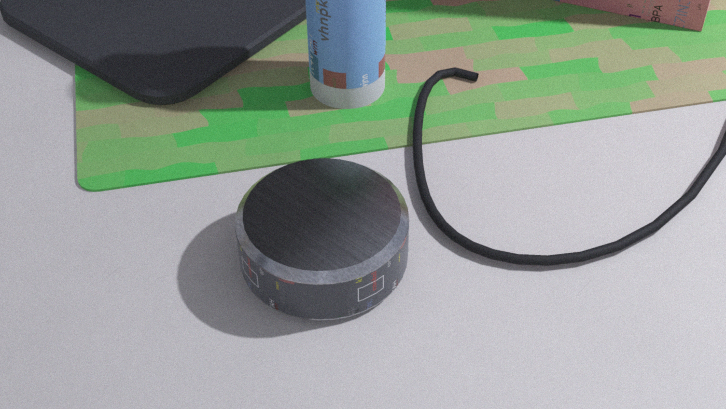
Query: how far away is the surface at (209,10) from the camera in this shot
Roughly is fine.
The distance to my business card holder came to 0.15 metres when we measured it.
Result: 0.67 metres.
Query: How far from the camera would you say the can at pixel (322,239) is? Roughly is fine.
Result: 0.49 metres.
